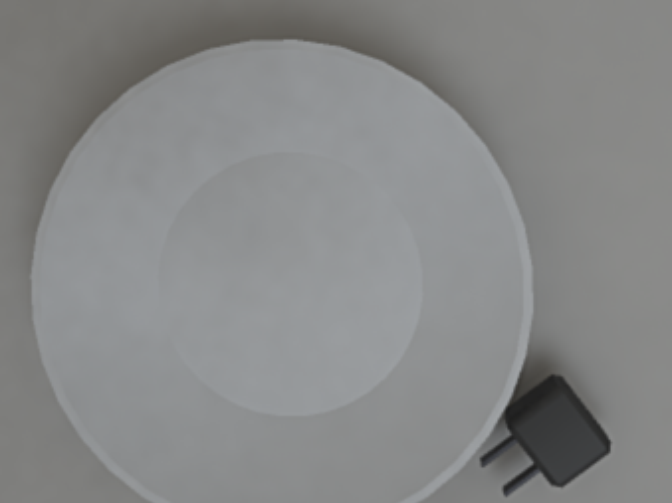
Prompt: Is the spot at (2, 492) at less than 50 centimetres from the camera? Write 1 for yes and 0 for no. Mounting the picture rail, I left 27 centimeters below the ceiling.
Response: 1.

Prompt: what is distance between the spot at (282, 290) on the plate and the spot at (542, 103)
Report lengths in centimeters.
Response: 11.1 centimetres.

